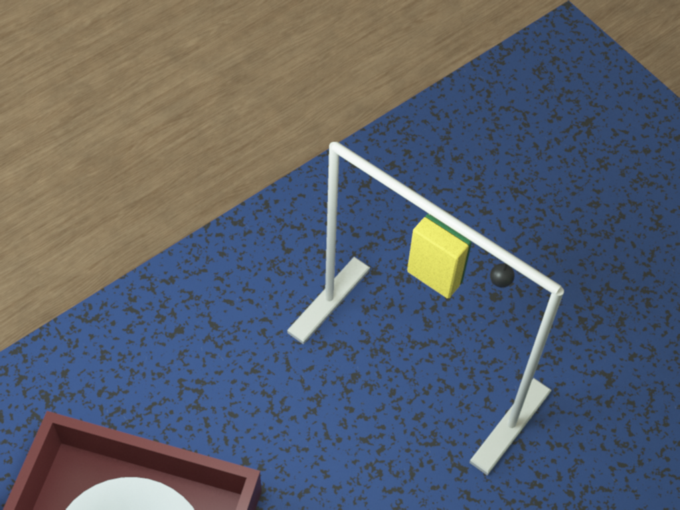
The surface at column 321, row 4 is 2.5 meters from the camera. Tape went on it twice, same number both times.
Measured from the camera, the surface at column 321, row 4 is 2.5 meters away.
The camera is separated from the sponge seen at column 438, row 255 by 1.2 meters.
